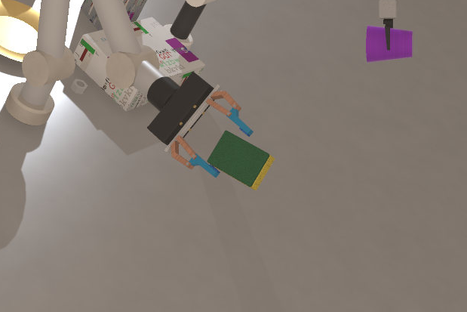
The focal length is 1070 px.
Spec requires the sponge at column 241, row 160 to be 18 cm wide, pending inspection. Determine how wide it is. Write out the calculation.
Depth ~ 157.8 cm
Edge pixels: (231, 176), (250, 143)
Size in the image = sqrt((250 - 231)**2 + (176 - 143)**2) = 38 px
Real size = depth * size in the image / focal length = 157.8 * 38 / 1070 = 5.6 cm
